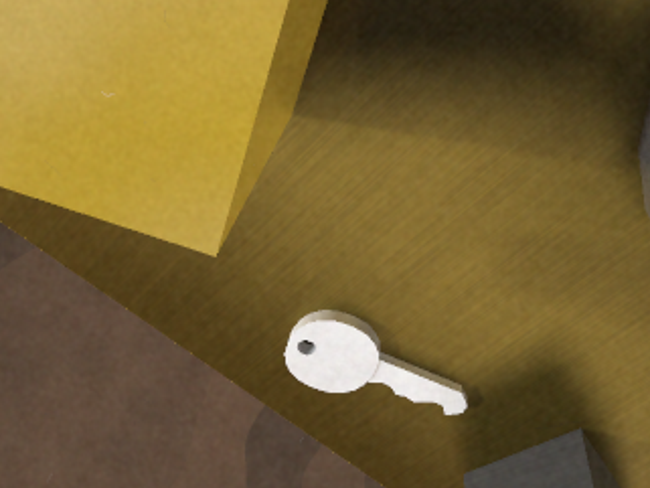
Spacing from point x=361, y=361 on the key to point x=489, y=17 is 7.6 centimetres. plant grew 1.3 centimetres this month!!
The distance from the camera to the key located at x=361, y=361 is 15 centimetres.
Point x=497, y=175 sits 12.6 centimetres from the camera.
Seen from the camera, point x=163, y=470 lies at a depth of 54.2 centimetres.
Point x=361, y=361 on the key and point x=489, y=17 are 7.6 centimetres apart.
